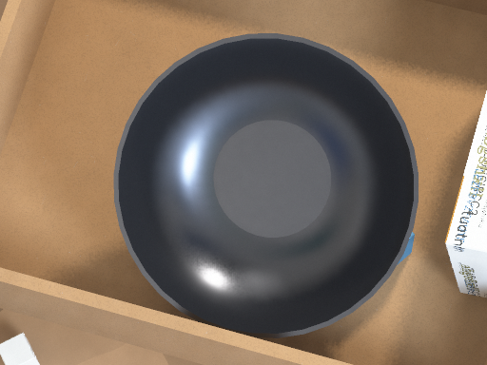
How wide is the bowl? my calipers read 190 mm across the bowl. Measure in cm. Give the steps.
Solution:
Actual size = 19.0 cm (from the question)
There's nothing to calculate: the width is 19.0 cm.
